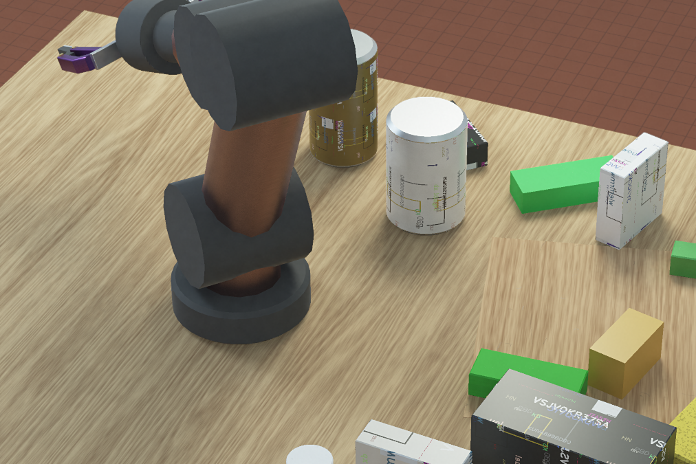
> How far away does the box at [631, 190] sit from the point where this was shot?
Approx. 1.95m
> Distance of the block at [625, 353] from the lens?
Approx. 1.79m
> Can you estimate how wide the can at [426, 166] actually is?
Approx. 0.07m
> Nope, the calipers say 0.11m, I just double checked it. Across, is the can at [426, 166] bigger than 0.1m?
Yes
